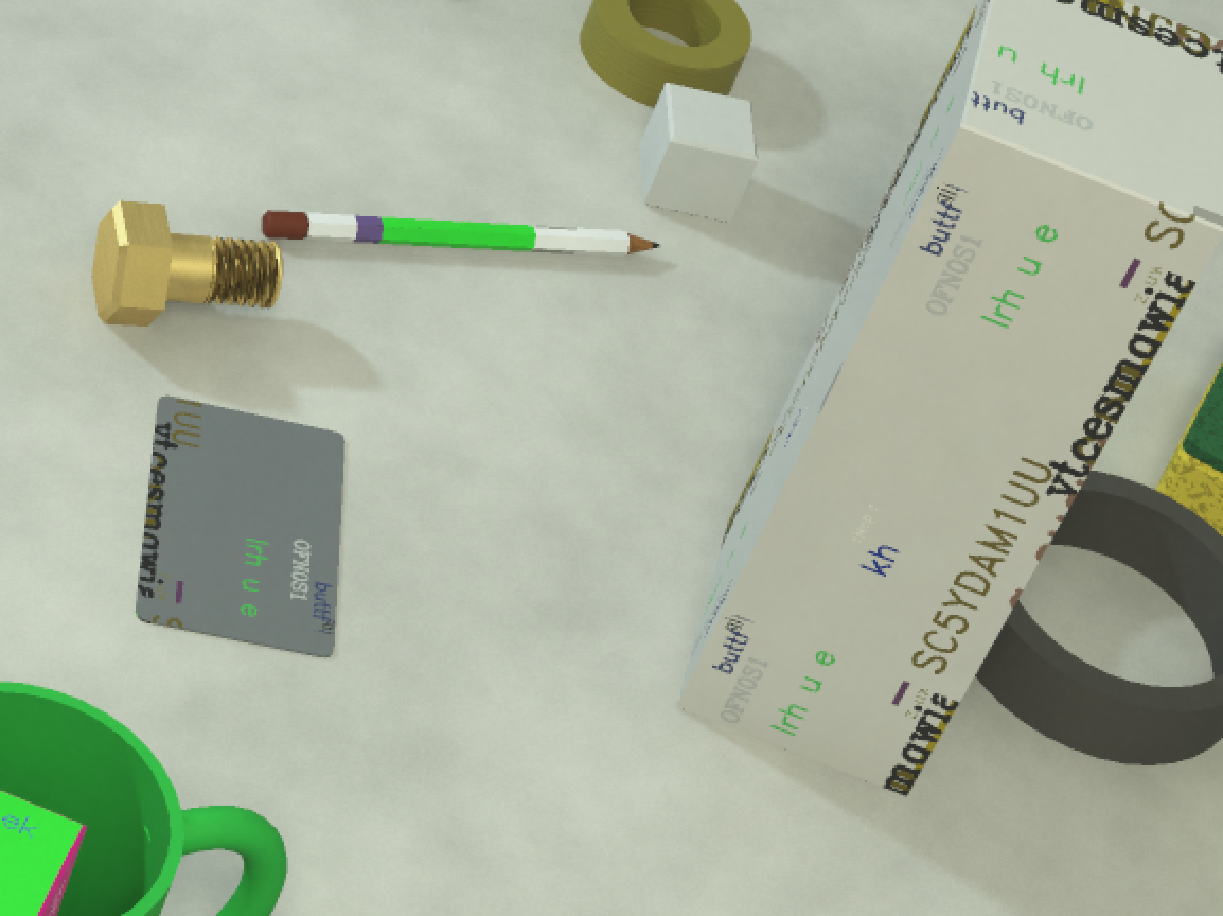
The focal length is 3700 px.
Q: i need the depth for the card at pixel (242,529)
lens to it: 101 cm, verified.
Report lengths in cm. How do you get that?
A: Depth = 101.0 cm, as given
So the depth is 101.0 cm.
